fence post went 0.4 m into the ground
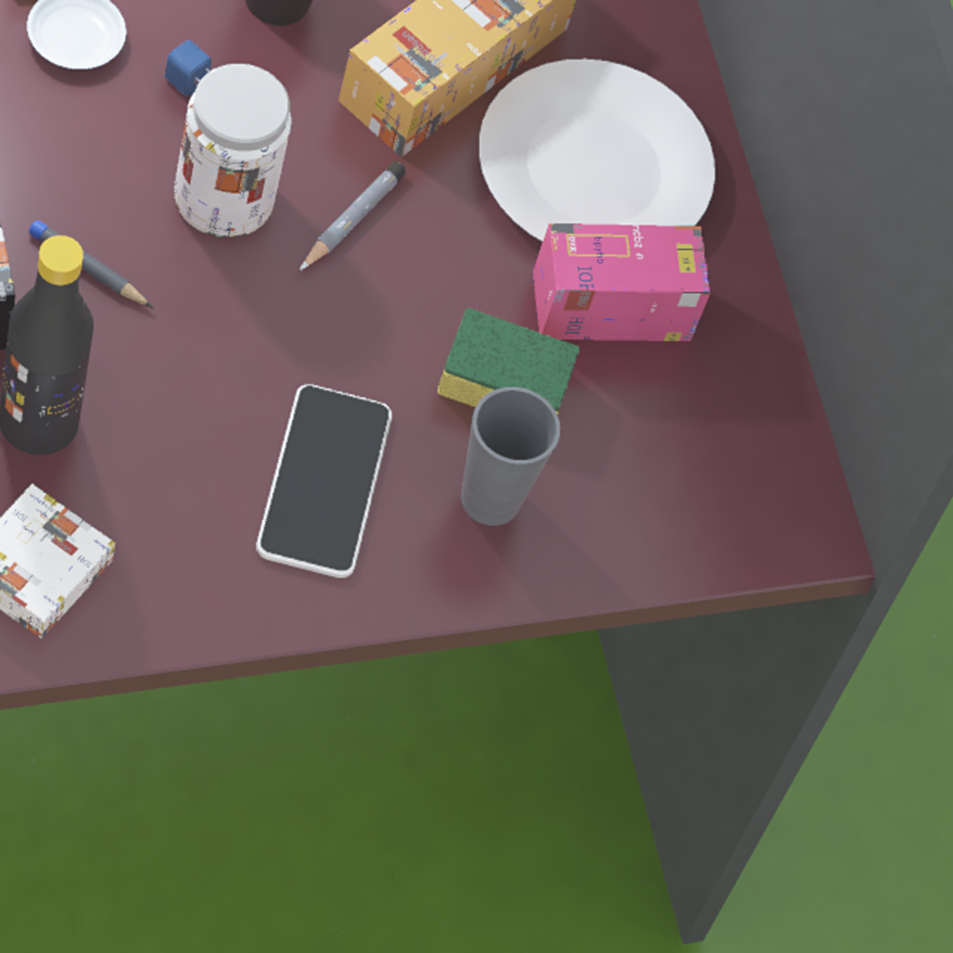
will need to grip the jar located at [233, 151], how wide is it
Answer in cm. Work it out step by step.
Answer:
Distance from the camera: about 287.4 cm
Endpoints: (183, 140), (282, 160)
Span in pixels = sqrt((282 - 183)^2 + (160 - 140)^2) = 101 px
Focal length: about 3810 px
True span = distance from the camera * span in pixels / focal length = 287.4 * 101 / 3810 = 7.6 cm
